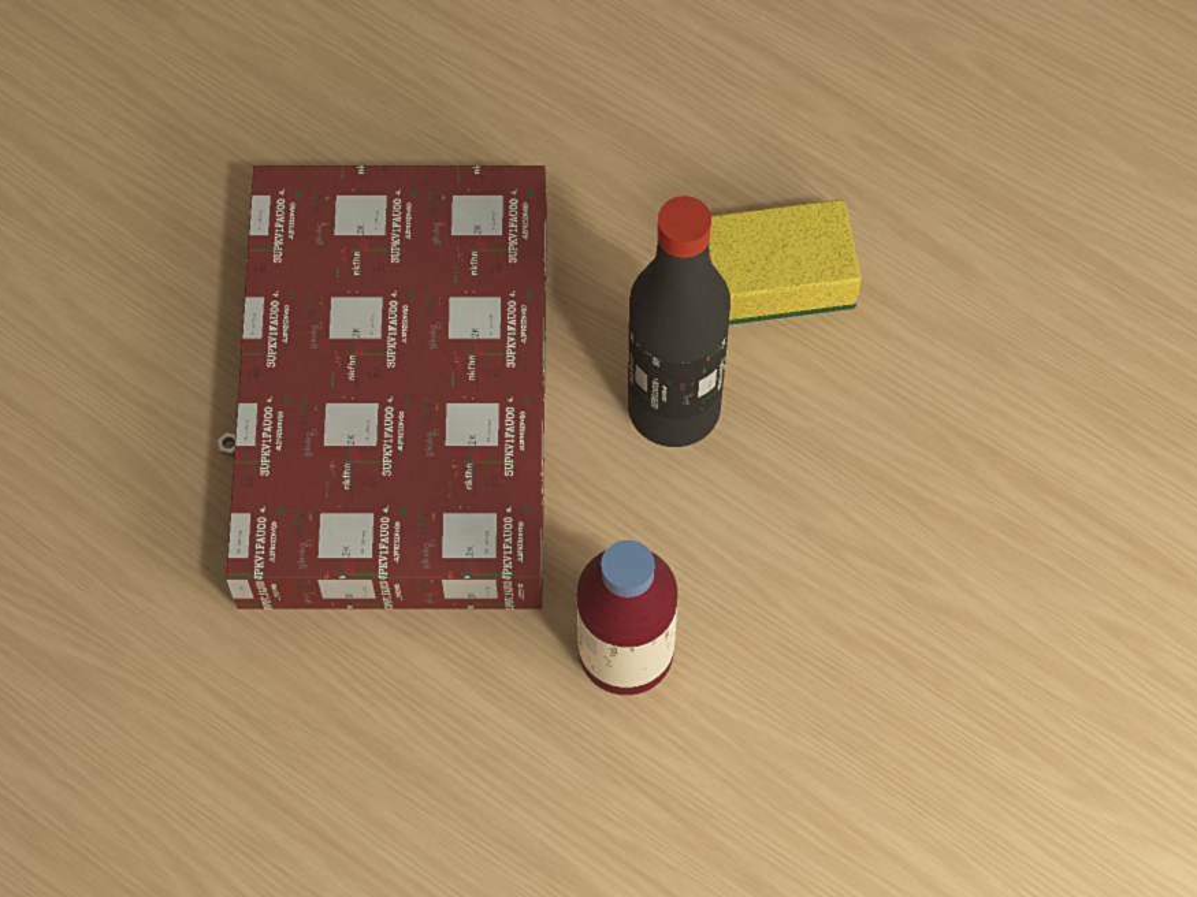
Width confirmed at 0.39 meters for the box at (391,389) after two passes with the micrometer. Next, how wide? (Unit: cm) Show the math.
Actual size = 39.0 cm (from the question)
Answer: 39.0 cm
